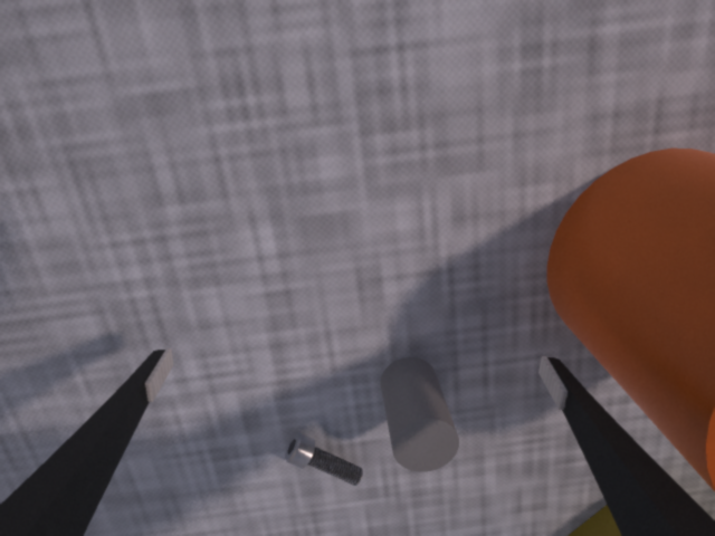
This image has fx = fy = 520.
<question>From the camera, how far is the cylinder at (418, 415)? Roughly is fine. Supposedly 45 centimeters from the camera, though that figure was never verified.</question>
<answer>17 centimeters from the camera.</answer>
